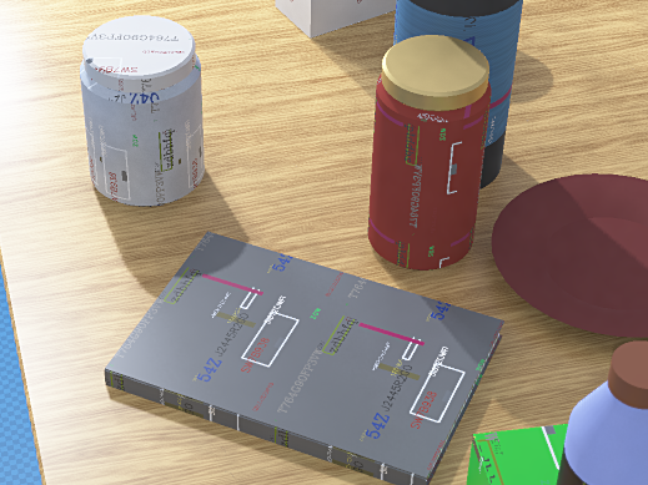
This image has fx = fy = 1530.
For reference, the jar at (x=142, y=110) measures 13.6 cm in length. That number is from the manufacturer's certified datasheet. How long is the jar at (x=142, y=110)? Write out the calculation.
True span ≈ 13.6 cm (as stated)
So the length is 13.6 cm.
